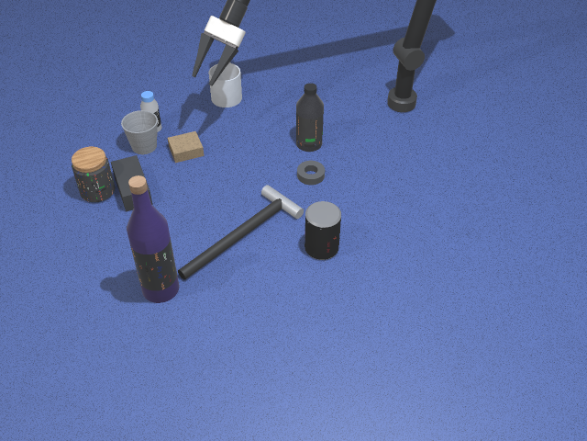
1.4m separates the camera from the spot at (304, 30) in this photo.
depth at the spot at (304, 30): 1.4m.
